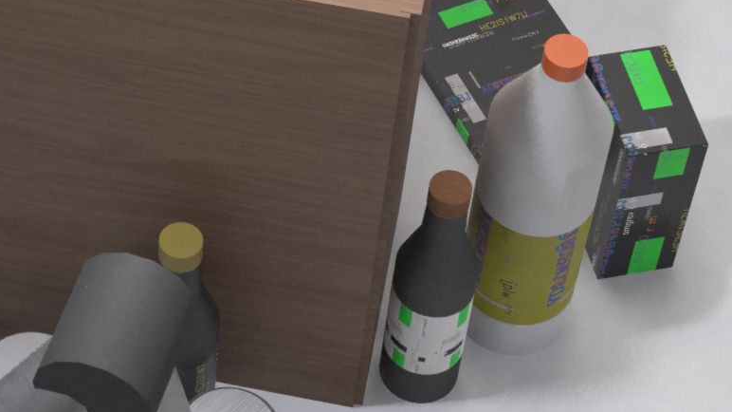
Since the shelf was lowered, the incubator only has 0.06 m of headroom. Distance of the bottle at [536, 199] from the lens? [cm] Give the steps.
Physical size ≈ 8.6 cm
Edges: (476, 179), (594, 208)
Size in pixels = √((594 - 476)² + (208 - 179)²) = 122 px
Focal length ≈ 2640 px
Distance from the camera = focal length · physical size / size in pixels = 2640 · 8.6 / 122 = 186.1 cm
